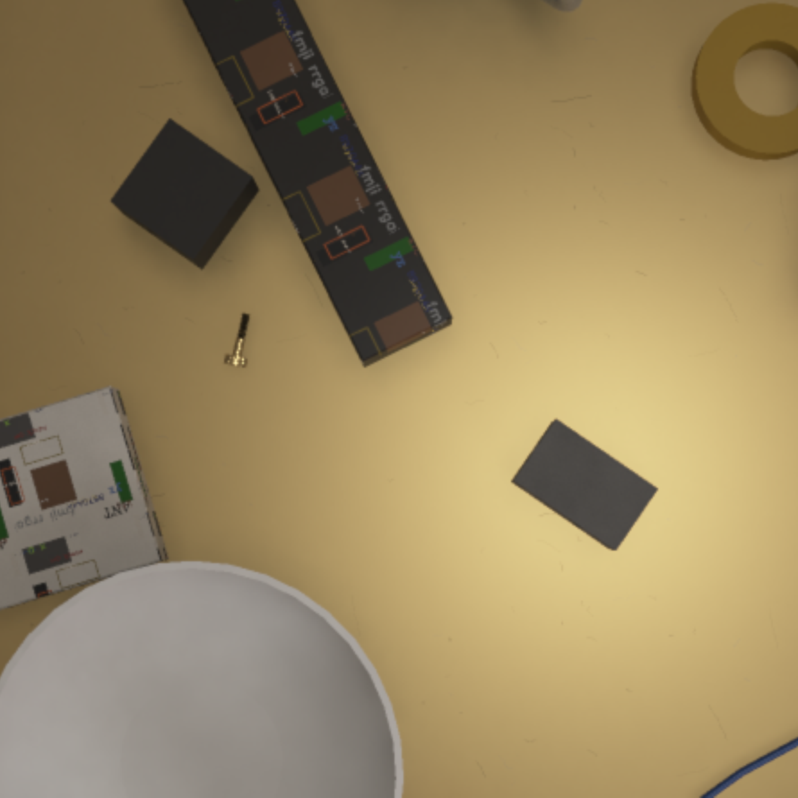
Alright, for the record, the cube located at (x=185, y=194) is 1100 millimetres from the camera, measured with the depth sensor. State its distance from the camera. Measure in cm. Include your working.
Depth ≈ 110.0 cm (from the question)
There's nothing to calculate: the depth is 110.0 cm.
